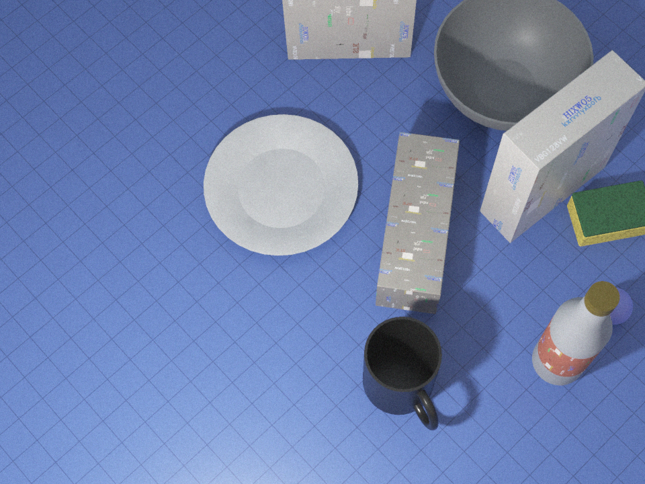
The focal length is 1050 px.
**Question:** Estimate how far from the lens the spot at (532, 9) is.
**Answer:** ~1319 millimetres.

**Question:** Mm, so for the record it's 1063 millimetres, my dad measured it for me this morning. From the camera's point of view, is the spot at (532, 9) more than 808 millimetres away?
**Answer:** Yes.

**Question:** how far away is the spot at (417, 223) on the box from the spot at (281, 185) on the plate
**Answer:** ~154 millimetres.

